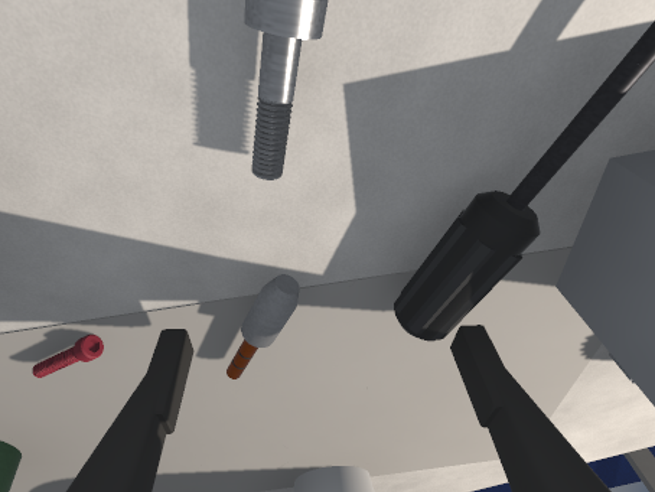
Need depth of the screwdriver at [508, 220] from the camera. 0.095 metres
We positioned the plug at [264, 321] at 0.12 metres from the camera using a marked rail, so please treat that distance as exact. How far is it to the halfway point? 0.06 metres
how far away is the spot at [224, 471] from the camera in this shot 0.24 metres
